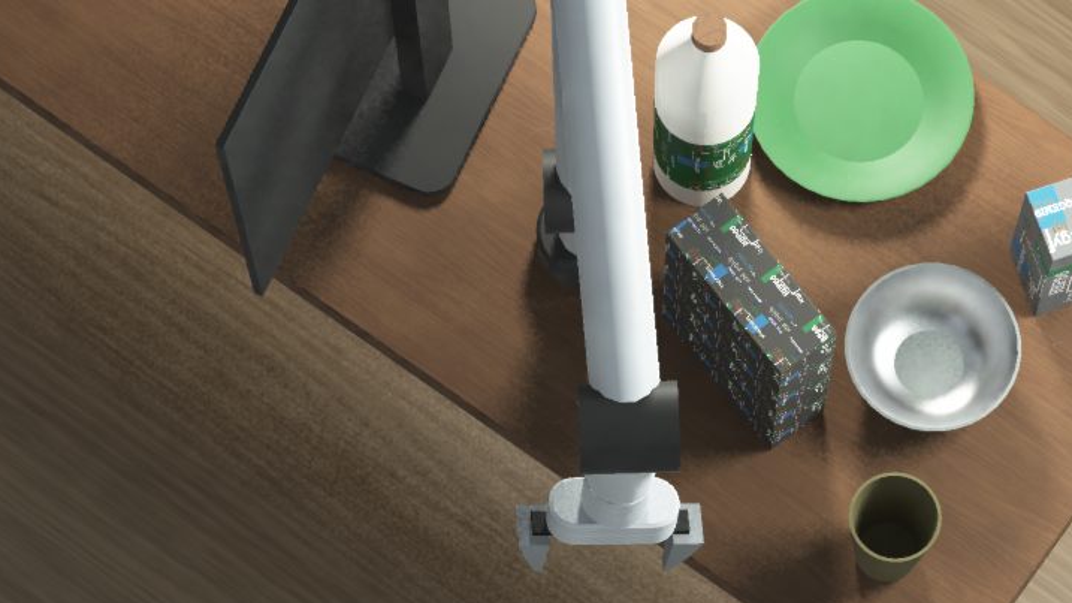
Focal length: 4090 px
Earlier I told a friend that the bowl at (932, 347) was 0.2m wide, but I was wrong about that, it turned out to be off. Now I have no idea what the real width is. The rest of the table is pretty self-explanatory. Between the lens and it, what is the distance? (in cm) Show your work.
Physical size ≈ 15.4 cm
Edge pixels: (845, 347), (1020, 347)
Size in the image = 1020 − 845 = 175 px
Distance from the camera = focal length × physical size ÷ size in the image = 4090 × 15.4 ÷ 175 = 359.9 cm
